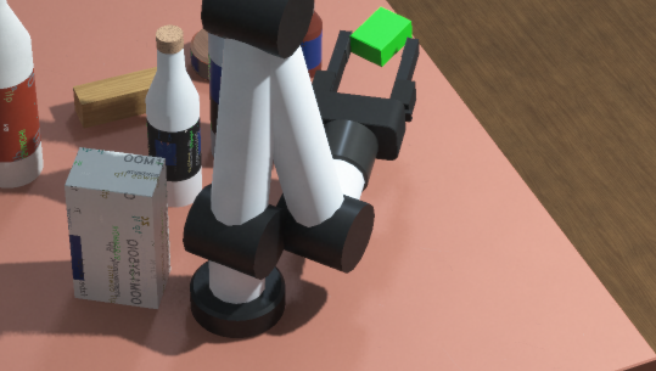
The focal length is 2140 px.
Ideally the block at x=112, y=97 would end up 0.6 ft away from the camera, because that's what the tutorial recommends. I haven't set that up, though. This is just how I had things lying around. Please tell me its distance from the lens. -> 8.3 ft.
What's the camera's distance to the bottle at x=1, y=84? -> 7.8 ft.
